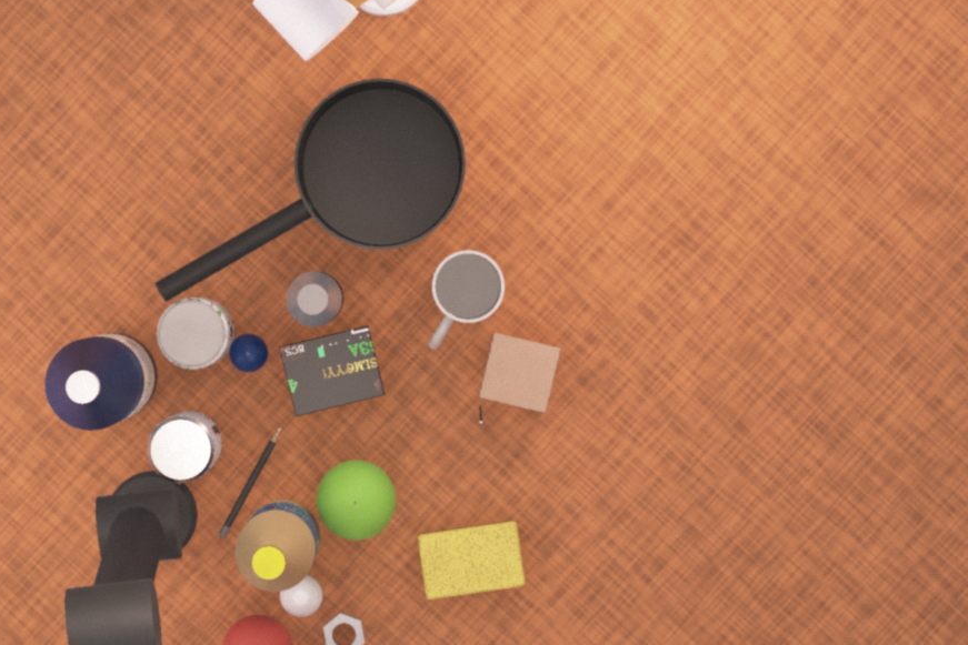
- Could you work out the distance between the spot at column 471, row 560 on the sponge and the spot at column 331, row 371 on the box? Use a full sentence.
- Taking depth into account, the spot at column 471, row 560 on the sponge and the spot at column 331, row 371 on the box are 0.24 m apart.
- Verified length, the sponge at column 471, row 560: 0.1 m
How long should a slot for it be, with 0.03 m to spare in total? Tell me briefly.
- It works out to 0.13 m.
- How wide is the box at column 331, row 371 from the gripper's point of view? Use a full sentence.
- For the box at column 331, row 371, the width is 0.09 m.
